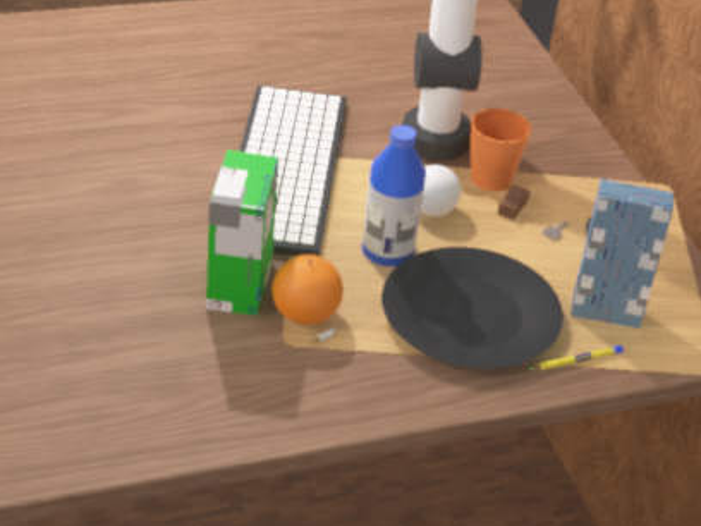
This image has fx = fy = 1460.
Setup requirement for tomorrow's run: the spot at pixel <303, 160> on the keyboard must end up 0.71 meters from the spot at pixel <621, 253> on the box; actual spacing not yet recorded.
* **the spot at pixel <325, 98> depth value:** 2.07 meters
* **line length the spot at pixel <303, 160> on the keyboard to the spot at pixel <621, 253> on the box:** 0.47 meters
